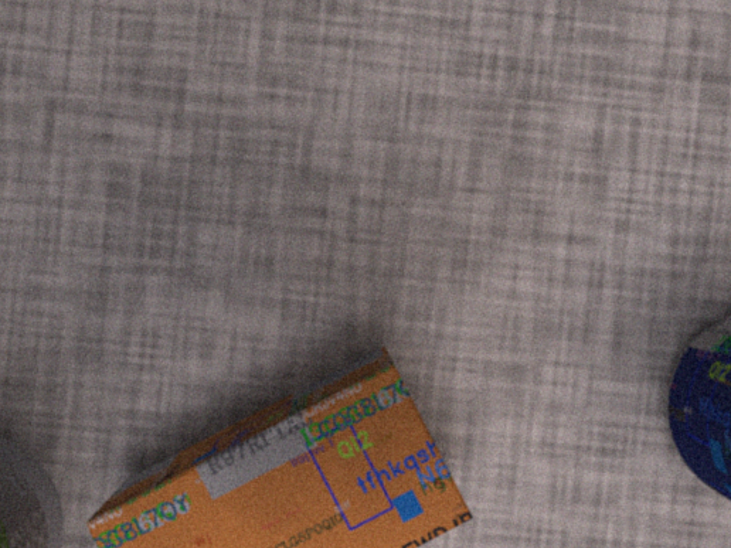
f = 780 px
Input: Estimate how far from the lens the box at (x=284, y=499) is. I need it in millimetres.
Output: 219 mm.
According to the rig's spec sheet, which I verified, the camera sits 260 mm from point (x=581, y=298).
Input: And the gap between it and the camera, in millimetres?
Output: 260 mm.
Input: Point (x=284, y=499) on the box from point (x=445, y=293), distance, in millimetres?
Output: 85 mm.
